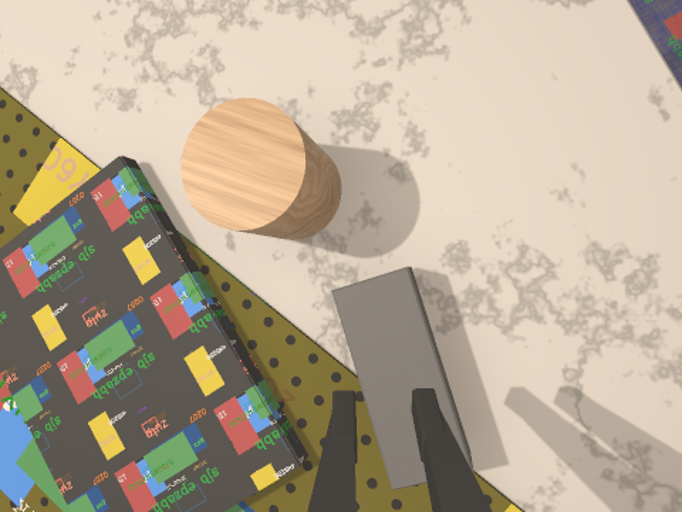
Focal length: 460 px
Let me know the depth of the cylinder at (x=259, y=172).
177 mm
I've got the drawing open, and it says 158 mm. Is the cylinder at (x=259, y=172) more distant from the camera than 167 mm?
Nope
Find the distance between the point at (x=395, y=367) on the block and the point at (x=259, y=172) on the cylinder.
90 mm
